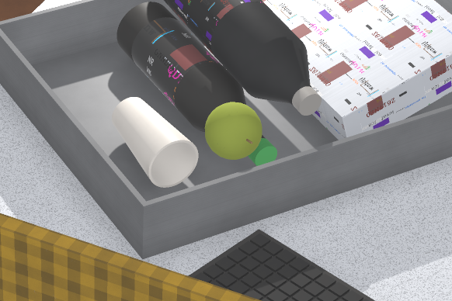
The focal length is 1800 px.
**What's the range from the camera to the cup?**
2.05 m.

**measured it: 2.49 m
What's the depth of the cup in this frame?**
2.49 m.

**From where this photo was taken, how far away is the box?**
2.68 m.

